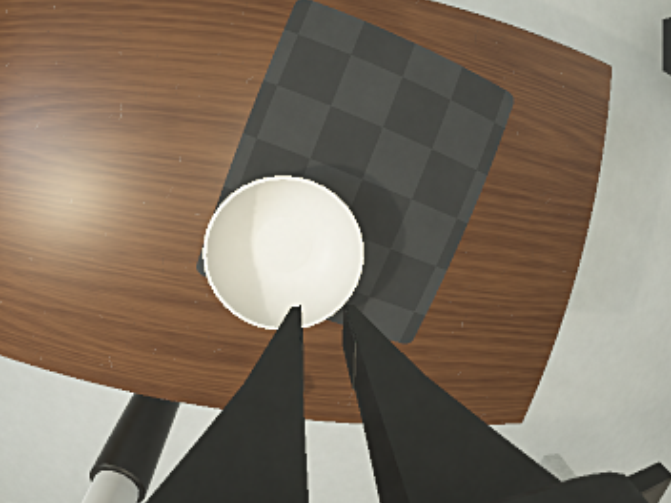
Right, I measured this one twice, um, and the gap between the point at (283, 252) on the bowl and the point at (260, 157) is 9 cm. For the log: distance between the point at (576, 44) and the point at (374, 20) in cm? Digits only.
114.9

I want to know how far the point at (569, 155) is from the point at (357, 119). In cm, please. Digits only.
23.7

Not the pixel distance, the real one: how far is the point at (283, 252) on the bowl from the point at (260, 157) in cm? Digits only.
9

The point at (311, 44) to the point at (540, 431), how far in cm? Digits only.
169.5

